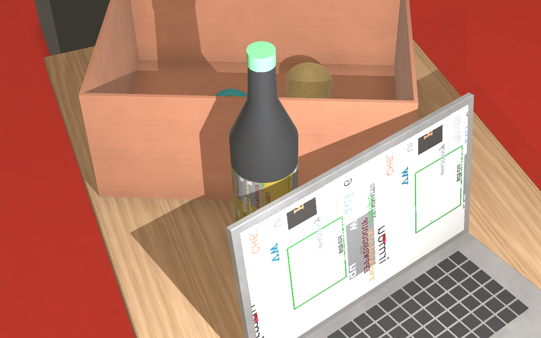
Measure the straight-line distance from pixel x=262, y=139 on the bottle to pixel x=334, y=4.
My estimate is 424 millimetres.
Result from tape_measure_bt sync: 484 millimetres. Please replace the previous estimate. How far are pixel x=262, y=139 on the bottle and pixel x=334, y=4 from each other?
According to the information above, 484 millimetres.
